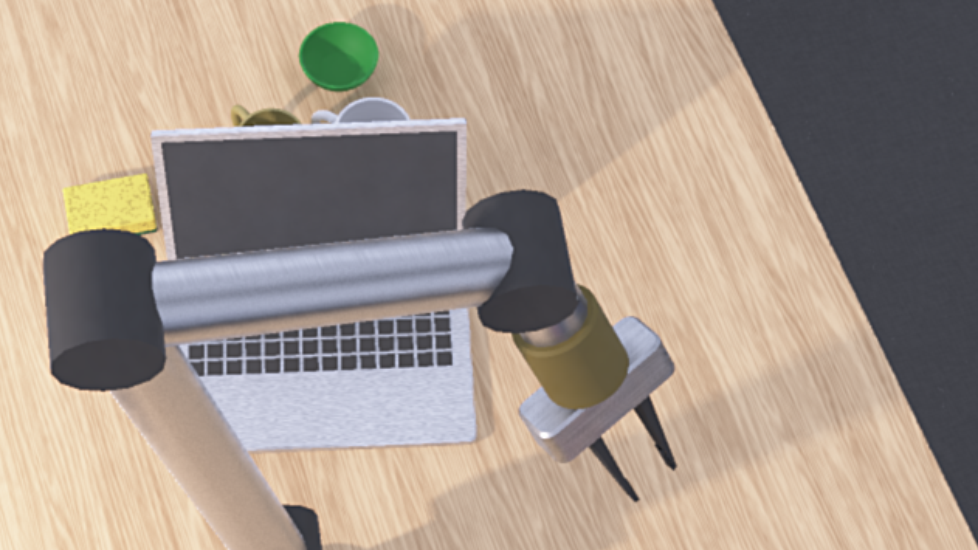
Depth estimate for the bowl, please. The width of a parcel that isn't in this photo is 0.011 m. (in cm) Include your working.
Real span ≈ 8.3 cm
Edges: (299, 56), (377, 56)
Apparent span = 377 - 299 = 78 px
Focal length ≈ 2120 px
Distance = focal length × real span / apparent span = 2120 × 8.3 / 78 = 225.6 cm
